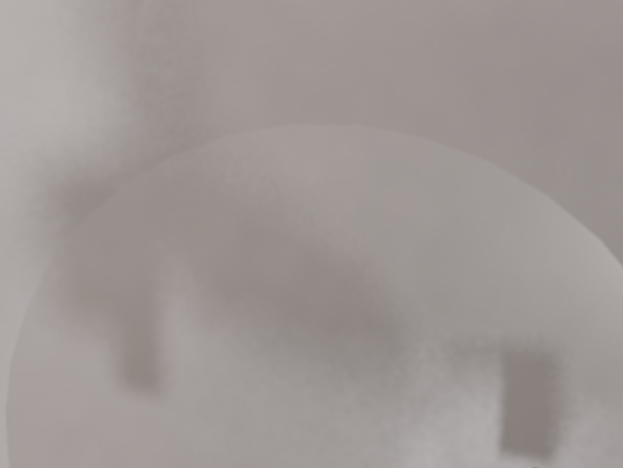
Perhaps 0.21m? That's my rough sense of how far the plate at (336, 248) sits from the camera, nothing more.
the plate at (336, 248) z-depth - 0.15m.
